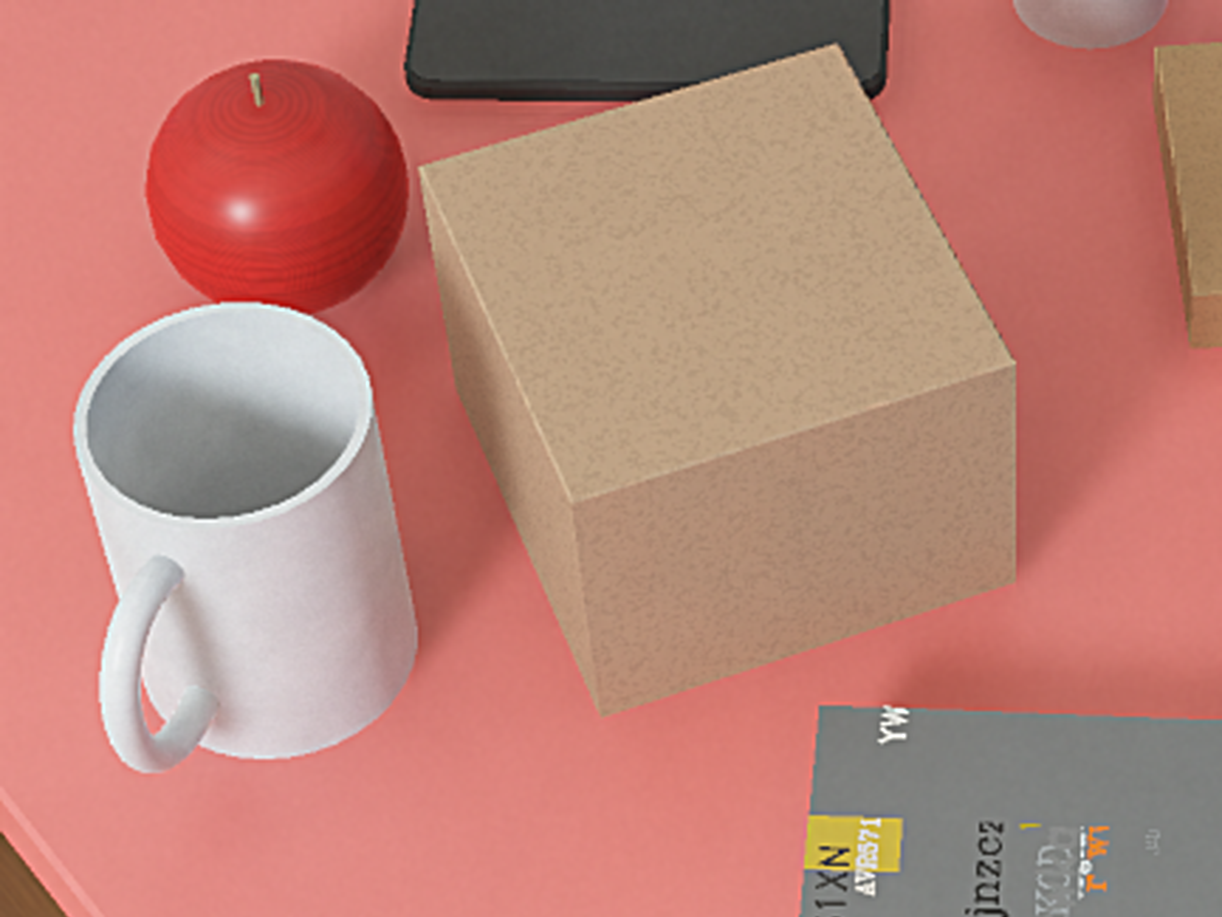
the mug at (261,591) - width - 2.9 inches
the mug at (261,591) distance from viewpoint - 39.2 inches
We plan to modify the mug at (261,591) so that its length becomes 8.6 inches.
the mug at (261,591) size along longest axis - 4.8 inches
